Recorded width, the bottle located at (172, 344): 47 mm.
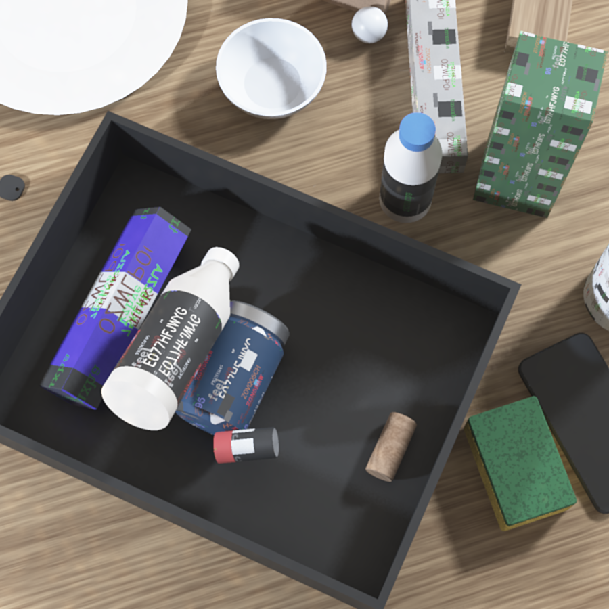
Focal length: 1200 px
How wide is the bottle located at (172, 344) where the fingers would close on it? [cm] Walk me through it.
Actual size = 4.7 cm (as stated)
Answer: 4.7 cm
